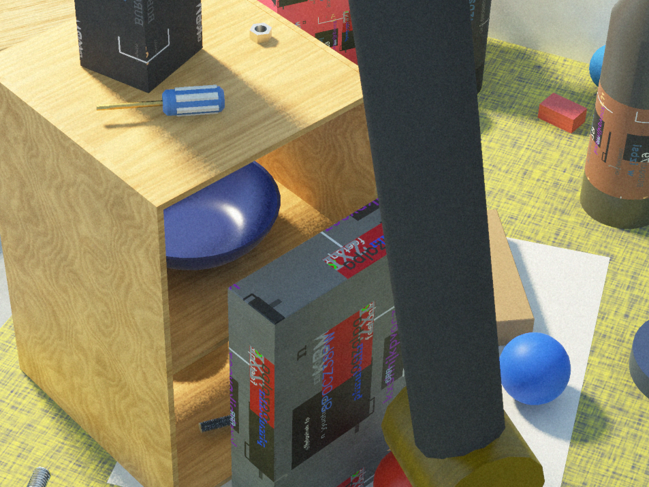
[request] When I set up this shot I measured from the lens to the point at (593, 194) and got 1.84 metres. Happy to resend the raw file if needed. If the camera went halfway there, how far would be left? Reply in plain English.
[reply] It works out to 0.92 metres.
